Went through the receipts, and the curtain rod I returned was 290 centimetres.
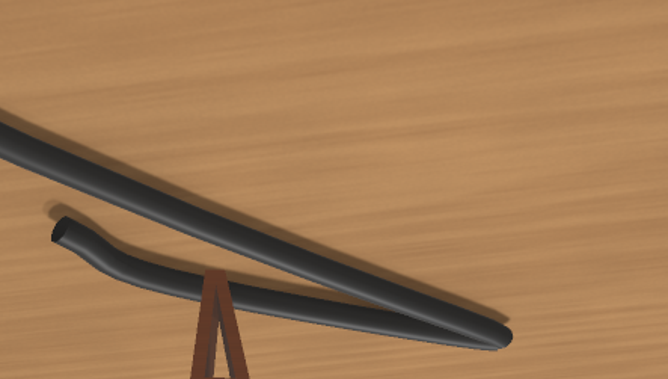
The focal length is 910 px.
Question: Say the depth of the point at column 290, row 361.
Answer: 23.1 centimetres

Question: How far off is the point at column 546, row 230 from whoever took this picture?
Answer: 19.2 centimetres

